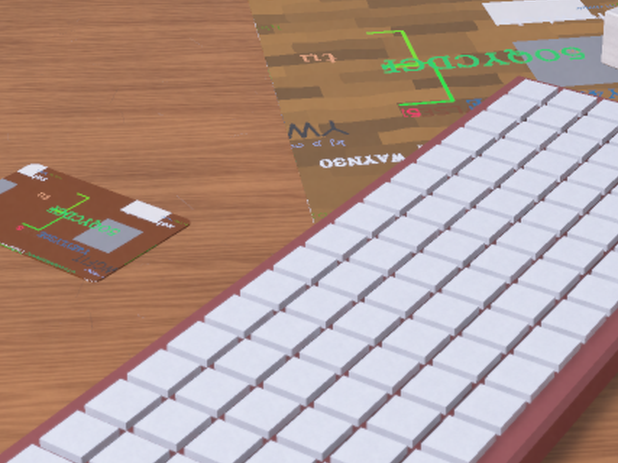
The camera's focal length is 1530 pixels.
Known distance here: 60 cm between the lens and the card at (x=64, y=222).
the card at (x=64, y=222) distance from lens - 60 cm
